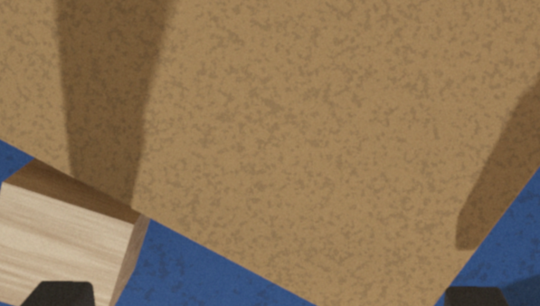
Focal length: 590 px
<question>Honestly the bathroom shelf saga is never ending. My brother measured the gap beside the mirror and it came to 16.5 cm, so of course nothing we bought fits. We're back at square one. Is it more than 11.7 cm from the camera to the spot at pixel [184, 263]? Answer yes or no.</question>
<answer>Yes.</answer>
